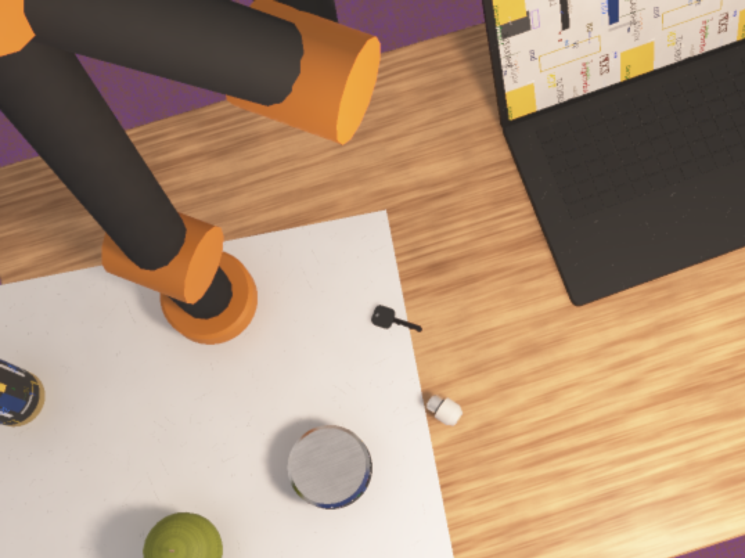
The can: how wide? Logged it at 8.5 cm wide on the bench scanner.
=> 8.5 cm.
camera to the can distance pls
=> Around 108.2 cm.
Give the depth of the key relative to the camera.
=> Around 114.6 cm.
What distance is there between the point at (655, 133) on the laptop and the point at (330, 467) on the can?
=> Around 51 cm.
